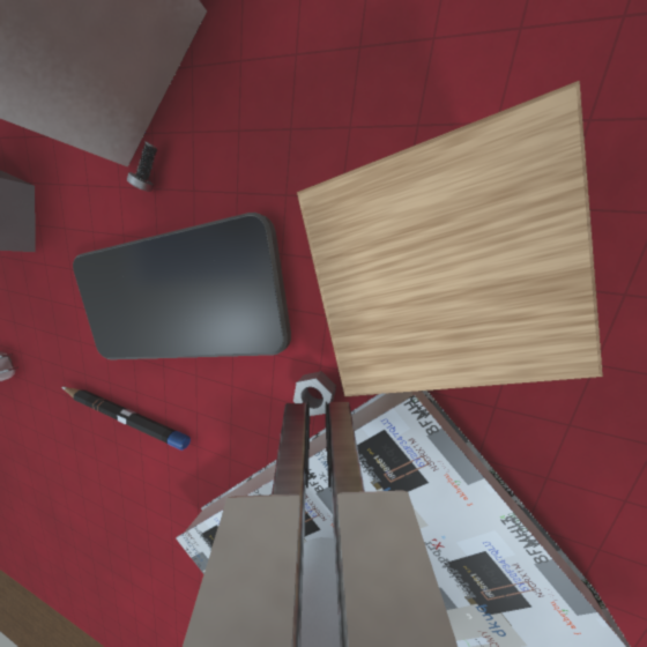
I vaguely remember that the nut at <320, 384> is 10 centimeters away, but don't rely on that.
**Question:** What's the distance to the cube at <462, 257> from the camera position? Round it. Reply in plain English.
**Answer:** Looks like 5 centimeters.

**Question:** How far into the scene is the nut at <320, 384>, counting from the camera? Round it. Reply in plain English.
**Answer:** 12 centimeters.

